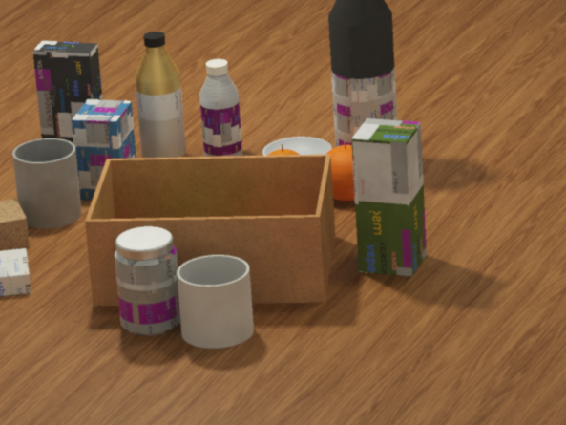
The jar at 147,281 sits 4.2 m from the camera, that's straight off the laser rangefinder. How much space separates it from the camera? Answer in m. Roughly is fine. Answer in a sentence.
That's 4.2 m.
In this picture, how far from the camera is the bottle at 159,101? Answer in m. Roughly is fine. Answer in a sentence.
It's 4.7 m away.
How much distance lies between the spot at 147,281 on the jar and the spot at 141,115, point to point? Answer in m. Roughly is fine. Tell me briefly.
0.6 m
